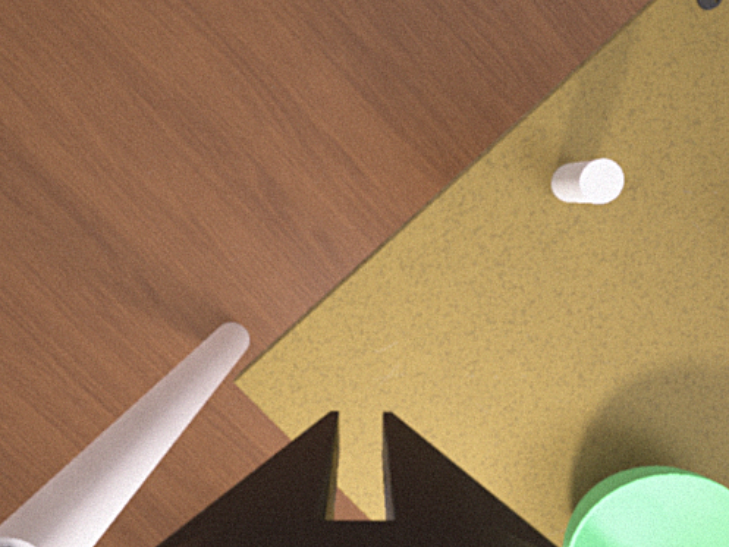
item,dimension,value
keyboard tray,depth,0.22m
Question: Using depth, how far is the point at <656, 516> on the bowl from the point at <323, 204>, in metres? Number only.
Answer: 0.978

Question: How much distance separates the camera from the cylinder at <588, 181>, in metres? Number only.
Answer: 0.411

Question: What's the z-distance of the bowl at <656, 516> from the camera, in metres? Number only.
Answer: 0.521

